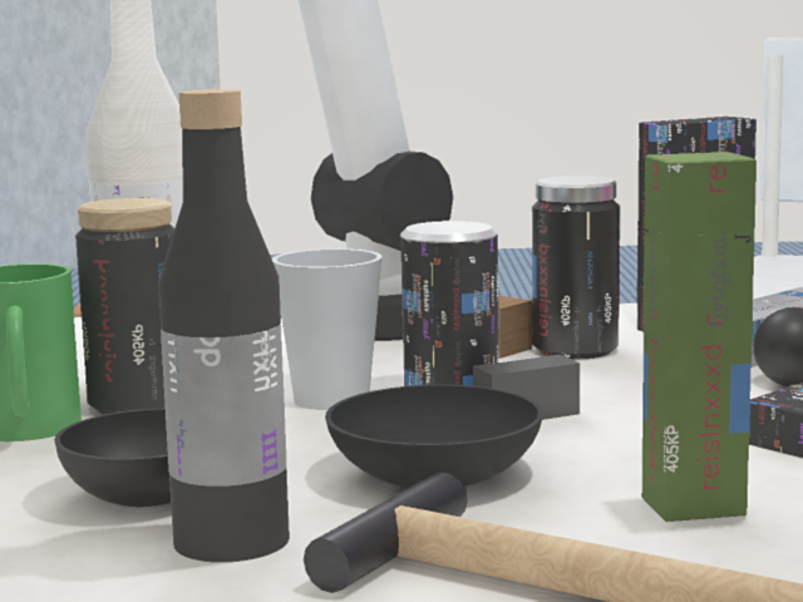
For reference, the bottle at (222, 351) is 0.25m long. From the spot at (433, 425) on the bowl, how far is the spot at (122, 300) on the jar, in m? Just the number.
0.25
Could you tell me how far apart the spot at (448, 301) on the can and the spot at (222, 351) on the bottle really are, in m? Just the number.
0.31
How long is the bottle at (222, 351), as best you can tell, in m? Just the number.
0.25
